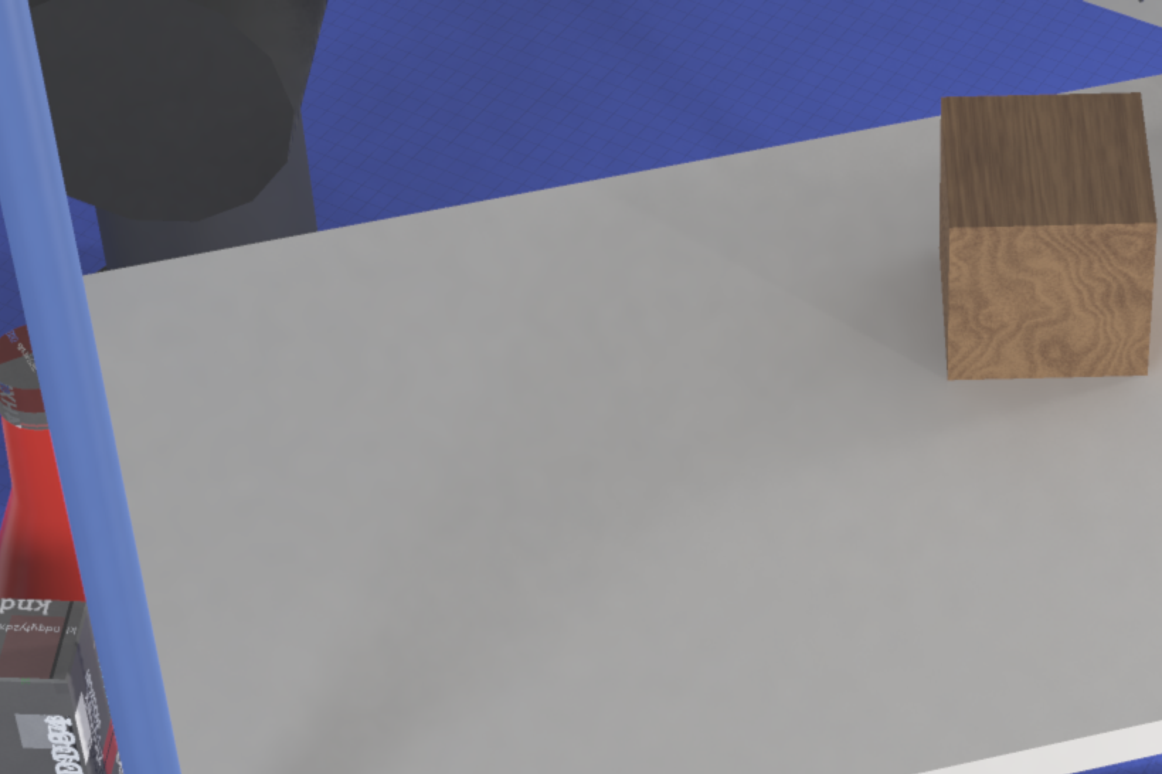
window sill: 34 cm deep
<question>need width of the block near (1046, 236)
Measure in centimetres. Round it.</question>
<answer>About 5 cm</answer>
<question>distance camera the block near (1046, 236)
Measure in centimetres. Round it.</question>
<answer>About 98 cm</answer>
